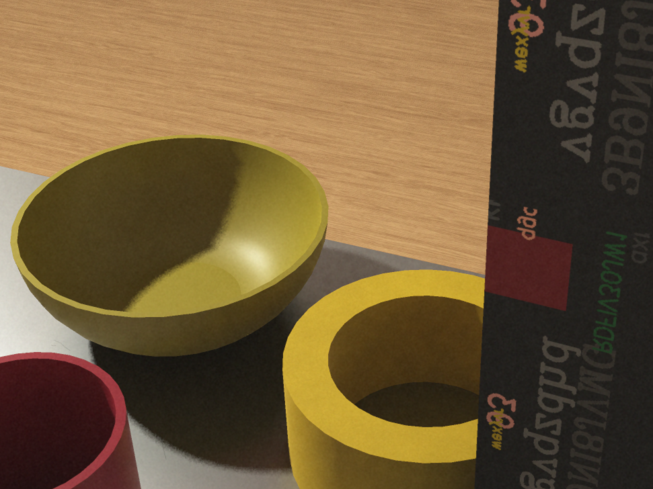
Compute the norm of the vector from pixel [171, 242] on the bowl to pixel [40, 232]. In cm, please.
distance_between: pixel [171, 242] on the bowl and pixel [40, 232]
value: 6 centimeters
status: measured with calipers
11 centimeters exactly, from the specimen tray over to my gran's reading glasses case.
6 centimeters.
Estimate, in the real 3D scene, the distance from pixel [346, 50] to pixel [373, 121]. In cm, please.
Roughly 28 centimeters.
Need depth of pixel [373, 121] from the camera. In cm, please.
Roughly 218 centimeters.
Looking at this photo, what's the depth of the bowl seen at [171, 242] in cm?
Roughly 52 centimeters.
